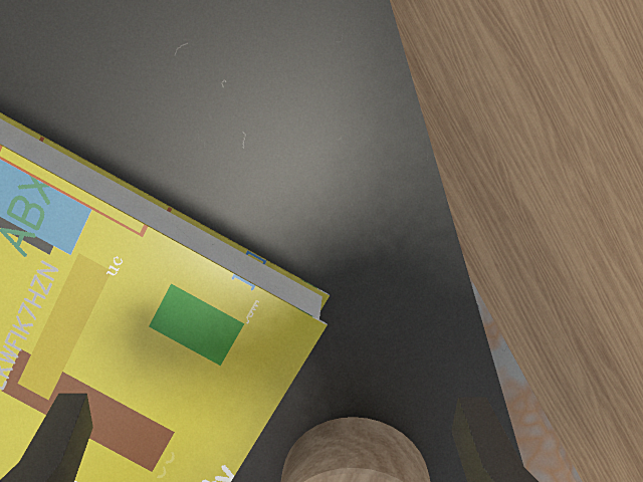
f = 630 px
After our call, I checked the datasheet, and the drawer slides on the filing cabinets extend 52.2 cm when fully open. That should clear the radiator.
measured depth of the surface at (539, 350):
87.6 cm
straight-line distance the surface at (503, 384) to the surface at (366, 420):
4.8 cm
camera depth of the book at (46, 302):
18.7 cm
